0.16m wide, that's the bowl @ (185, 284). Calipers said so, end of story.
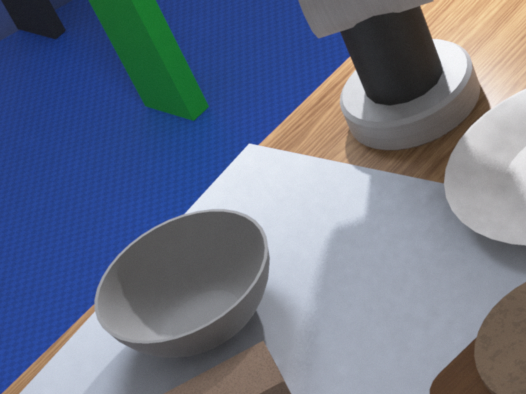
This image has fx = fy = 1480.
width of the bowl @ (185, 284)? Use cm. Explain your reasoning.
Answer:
Physical size = 16.0 cm (as stated)
No estimate is needed, so the answer is 16.0 cm.
